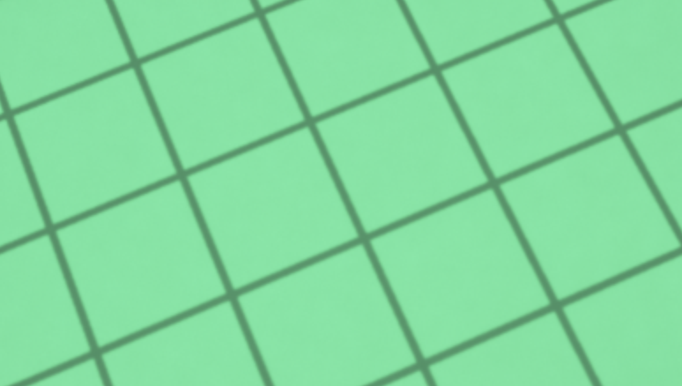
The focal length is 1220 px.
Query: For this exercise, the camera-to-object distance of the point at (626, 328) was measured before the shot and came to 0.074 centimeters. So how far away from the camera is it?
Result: That 0.074 centimeters doesn't fit this picture. I'd estimate 14.8 centimeters.
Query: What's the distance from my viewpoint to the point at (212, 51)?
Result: Approximately 16.8 centimeters.
